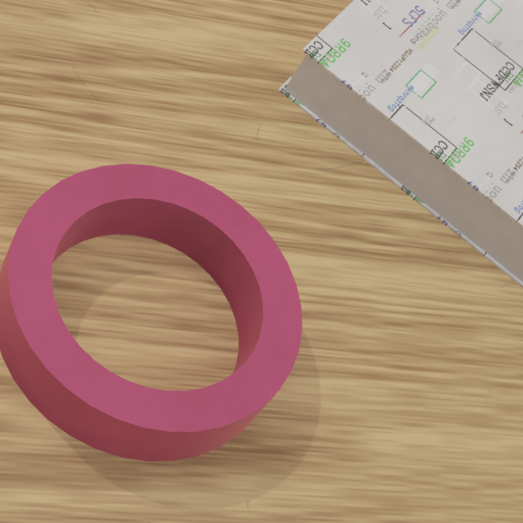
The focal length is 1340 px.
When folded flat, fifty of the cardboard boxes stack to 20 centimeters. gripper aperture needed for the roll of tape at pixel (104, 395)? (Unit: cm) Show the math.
Depth ≈ 45.3 cm
Endpoints: (10, 245), (283, 382)
Size in pixels = √((283 - 10)² + (382 - 245)²) = 305 px
Actual size = depth · size in pixels / focal length = 45.3 · 305 / 1340 = 10.3 cm
